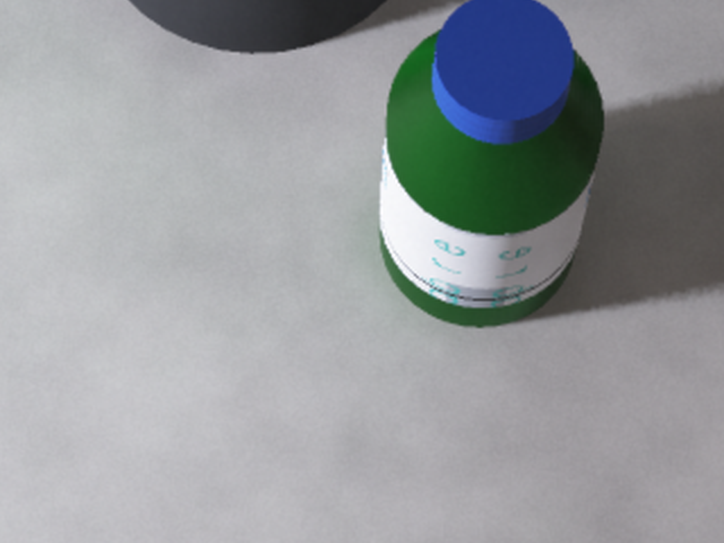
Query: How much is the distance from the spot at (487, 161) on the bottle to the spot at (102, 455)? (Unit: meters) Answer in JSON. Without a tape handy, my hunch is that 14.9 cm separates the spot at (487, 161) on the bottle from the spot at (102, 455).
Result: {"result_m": 0.133}
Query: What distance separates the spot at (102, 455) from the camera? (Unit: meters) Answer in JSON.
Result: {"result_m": 0.75}
